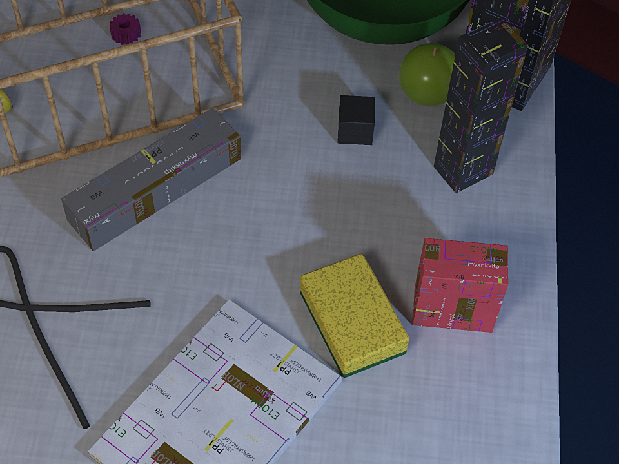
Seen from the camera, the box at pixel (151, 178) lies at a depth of 106.4 cm.
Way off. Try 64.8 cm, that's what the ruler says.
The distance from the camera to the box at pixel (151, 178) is 64.8 cm.
